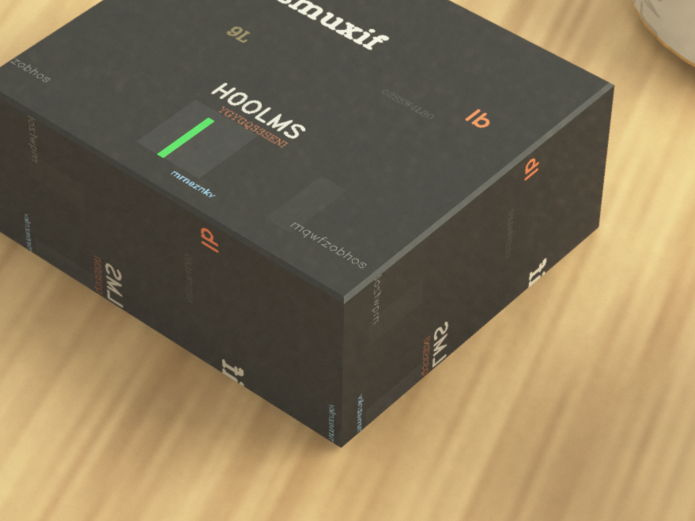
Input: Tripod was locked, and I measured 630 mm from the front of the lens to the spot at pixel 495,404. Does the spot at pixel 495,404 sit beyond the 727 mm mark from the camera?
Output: no
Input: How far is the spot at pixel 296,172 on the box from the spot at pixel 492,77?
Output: about 61 mm
